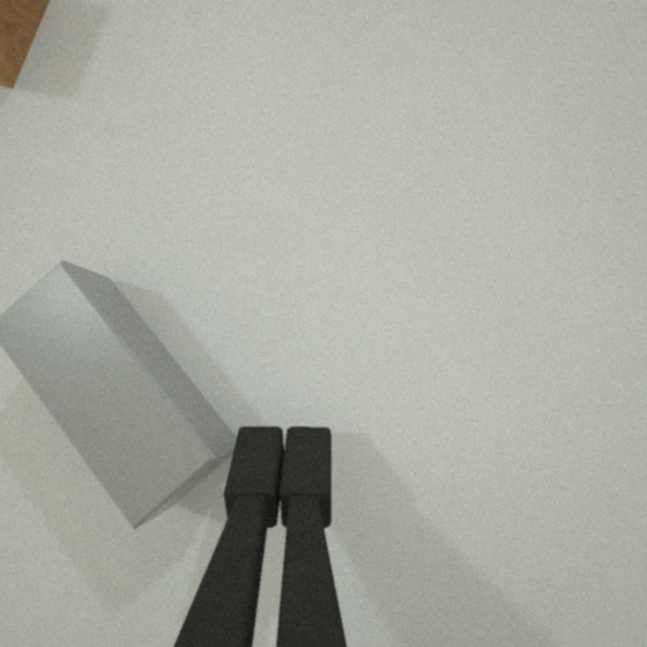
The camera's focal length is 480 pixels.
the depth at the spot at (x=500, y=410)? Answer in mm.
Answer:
Roughly 123 mm.
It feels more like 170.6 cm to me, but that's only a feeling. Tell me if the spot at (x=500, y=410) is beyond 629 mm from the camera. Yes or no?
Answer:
No.
